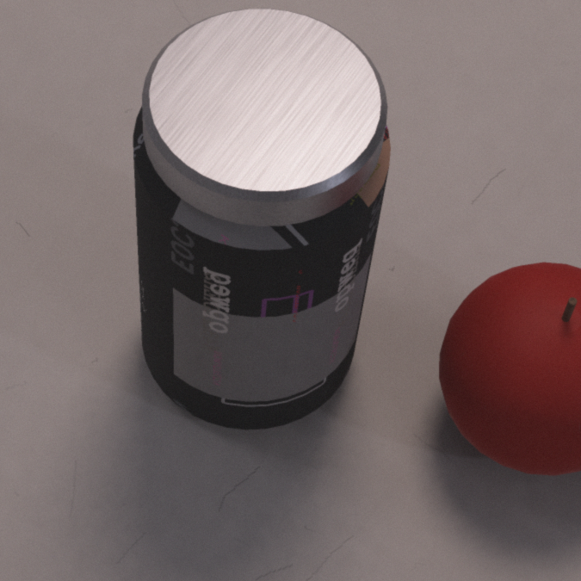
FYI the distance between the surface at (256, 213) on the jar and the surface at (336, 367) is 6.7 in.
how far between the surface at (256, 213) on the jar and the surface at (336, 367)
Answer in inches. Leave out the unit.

6.7

